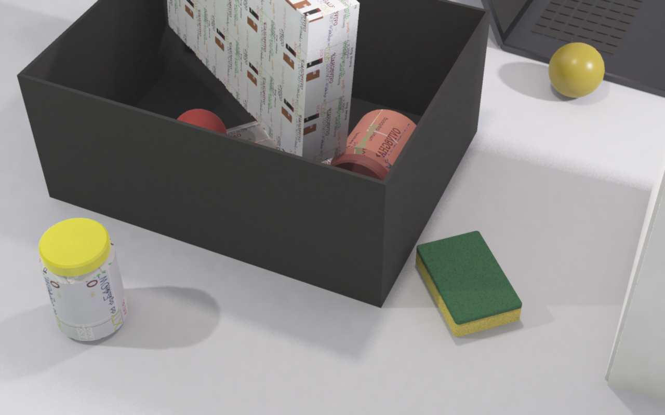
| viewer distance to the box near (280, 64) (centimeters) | 103 |
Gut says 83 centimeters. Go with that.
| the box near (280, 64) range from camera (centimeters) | 103 |
